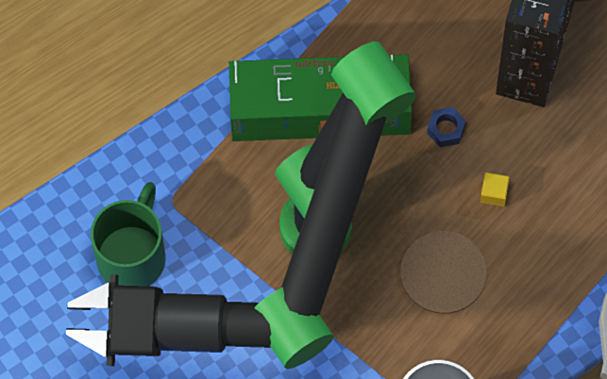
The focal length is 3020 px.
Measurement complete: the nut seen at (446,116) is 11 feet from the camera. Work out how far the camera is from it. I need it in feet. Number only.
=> 11
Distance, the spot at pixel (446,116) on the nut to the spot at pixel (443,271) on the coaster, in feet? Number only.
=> 0.6
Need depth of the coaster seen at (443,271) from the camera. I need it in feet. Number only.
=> 10.8
